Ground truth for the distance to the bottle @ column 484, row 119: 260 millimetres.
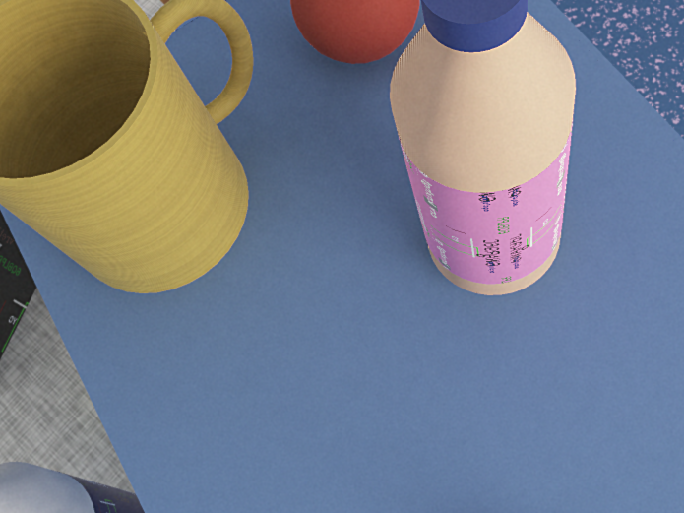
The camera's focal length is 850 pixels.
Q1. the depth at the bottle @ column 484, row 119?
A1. 260 millimetres

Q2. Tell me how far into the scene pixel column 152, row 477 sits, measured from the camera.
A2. 385 millimetres

